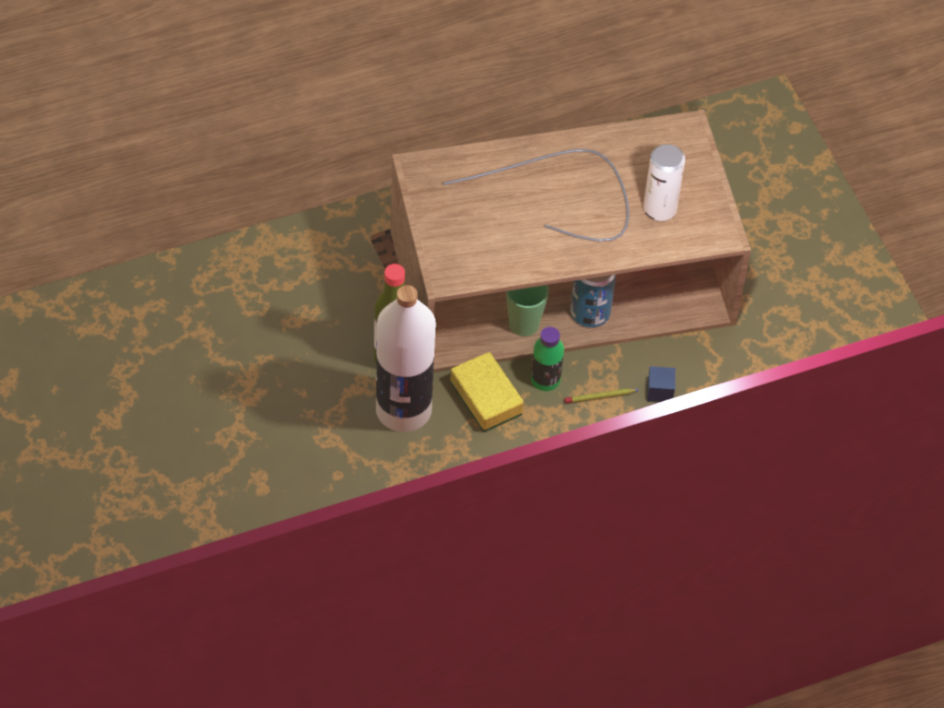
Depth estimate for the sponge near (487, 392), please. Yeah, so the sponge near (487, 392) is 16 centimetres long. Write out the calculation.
Actual span ≈ 16.0 cm, as given
Edge pixels: (466, 361), (506, 421)
Apparent span = √((506 - 466)² + (421 - 361)²) = 72 px
Focal length ≈ 2770 px
Distance from the camera = focal length · actual span / apparent span = 2770 · 16.0 / 72 = 615.6 cm
